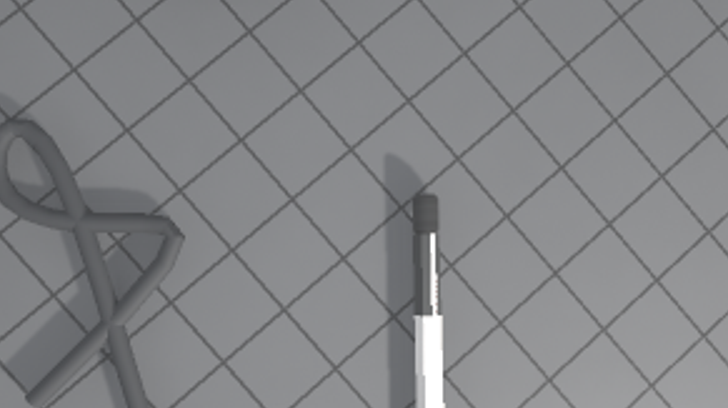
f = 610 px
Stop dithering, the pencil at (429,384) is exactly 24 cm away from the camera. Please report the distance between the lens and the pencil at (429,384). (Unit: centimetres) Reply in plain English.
The range from the camera to the pencil at (429,384) is 24 cm.
